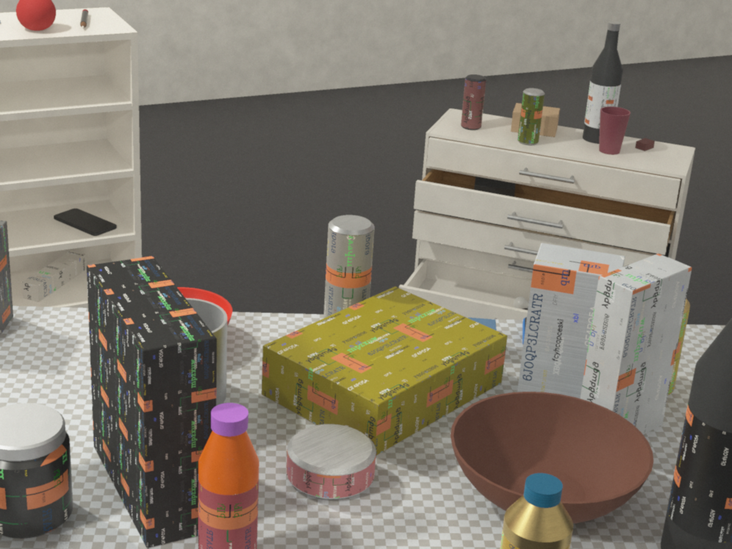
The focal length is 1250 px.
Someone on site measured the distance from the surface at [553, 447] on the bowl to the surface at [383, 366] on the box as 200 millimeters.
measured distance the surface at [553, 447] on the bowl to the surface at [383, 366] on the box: 200 millimeters
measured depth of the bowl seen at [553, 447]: 1323 millimeters
